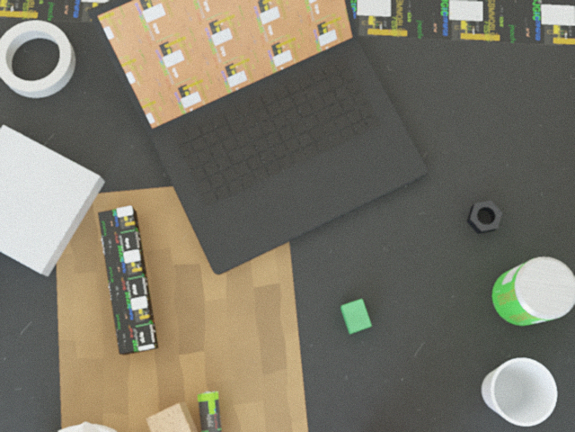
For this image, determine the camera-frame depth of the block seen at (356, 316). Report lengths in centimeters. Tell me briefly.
Maybe 98.3 cm.
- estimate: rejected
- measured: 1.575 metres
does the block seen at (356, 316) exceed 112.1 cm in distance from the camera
yes
